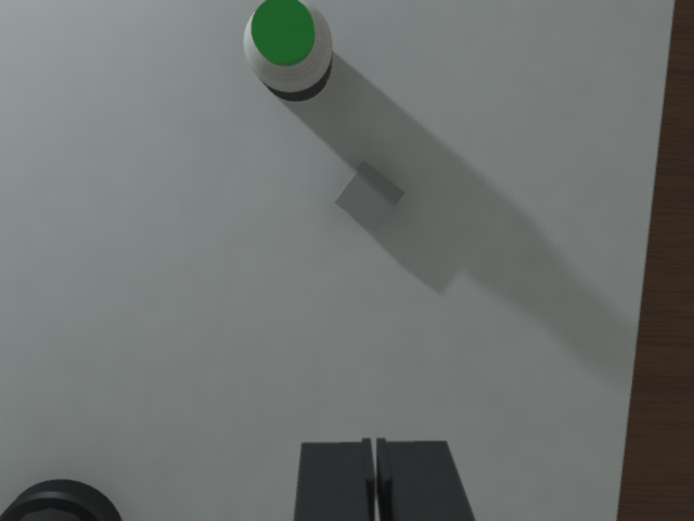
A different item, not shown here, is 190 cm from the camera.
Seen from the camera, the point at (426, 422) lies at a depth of 46 cm.
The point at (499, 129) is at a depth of 42 cm.
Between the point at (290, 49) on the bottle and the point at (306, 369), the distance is 24 cm.
